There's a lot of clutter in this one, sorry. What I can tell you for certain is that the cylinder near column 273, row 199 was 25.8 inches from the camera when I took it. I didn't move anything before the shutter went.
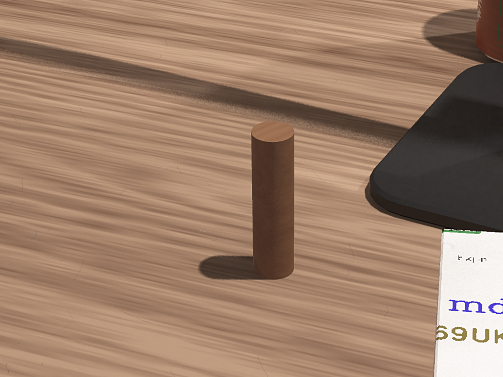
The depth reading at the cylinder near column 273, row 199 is 25.8 inches.
